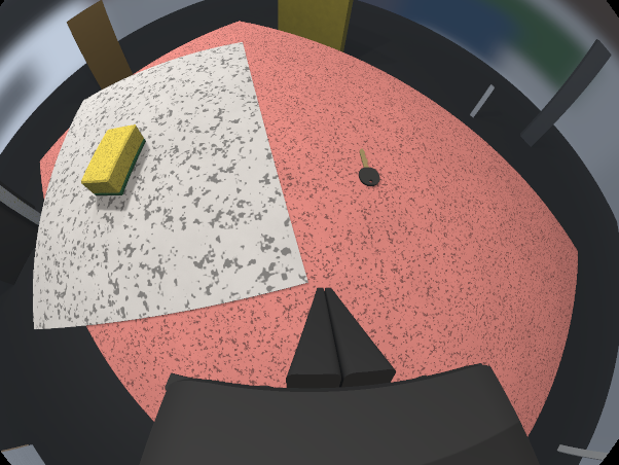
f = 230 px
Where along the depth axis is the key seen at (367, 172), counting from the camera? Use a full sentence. The camera sees the key seen at (367, 172) at a depth of 24.8 centimeters.
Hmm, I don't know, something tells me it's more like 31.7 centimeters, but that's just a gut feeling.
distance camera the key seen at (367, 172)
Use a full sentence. The z-distance from the camera to the key seen at (367, 172) is 24.8 centimeters.
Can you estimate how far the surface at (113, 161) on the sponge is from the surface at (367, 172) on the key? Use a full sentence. Measured in 3D, the distance from the surface at (367, 172) on the key to the surface at (113, 161) on the sponge is 29.3 centimeters.
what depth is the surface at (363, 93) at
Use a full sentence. Measured from the camera, the surface at (363, 93) is 30.8 centimeters away.
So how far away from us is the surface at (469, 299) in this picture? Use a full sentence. Relative to the camera, the surface at (469, 299) sits at a depth of 20.7 centimeters.
